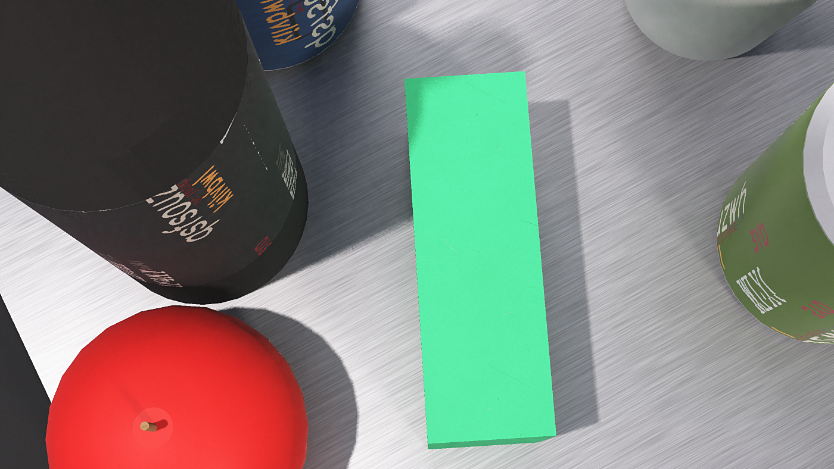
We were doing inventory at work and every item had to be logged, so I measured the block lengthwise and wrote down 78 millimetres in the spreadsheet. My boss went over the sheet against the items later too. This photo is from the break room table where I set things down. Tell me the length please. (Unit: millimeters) The answer is 78 millimetres.
